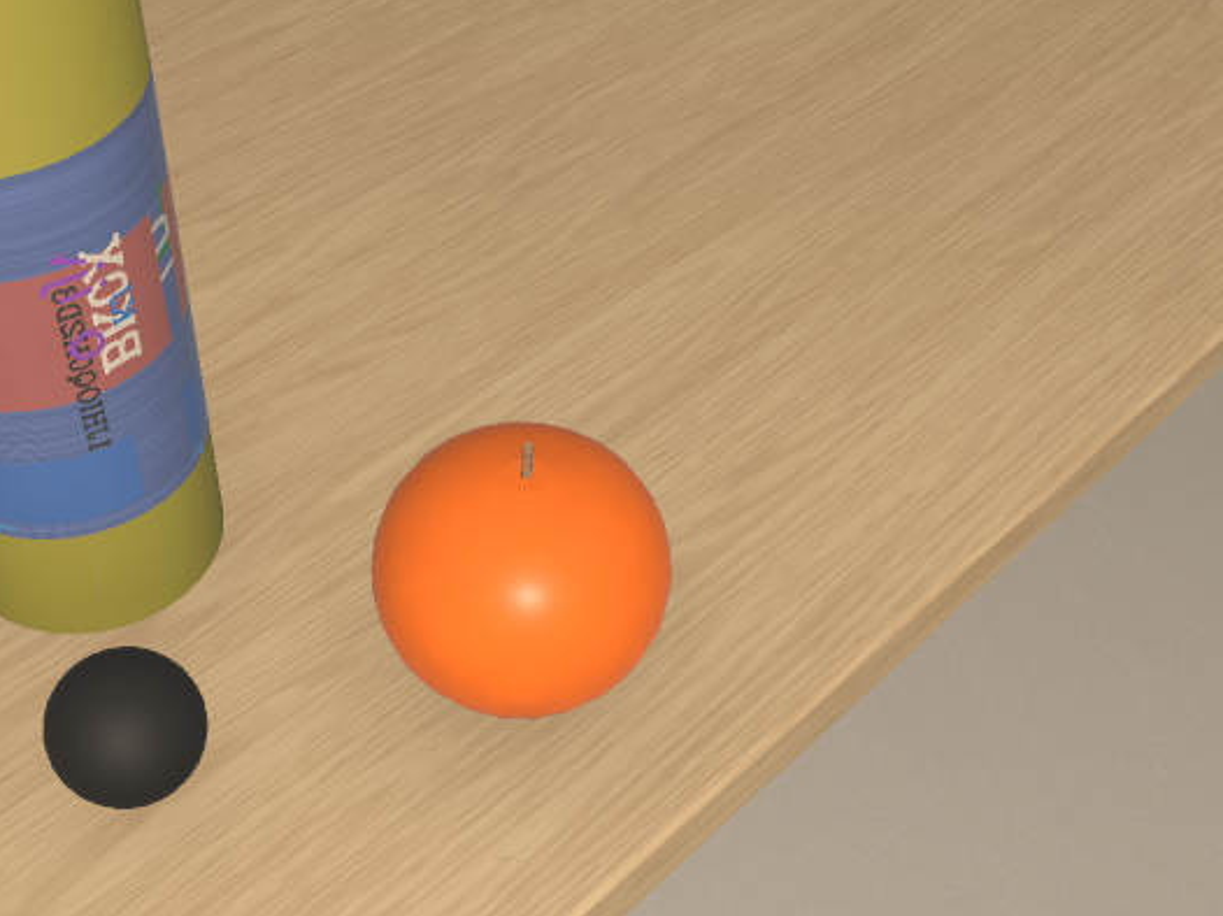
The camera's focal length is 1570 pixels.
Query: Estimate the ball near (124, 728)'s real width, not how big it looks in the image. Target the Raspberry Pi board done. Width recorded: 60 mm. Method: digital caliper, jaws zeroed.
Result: 39 mm.
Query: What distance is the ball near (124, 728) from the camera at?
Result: 368 mm.
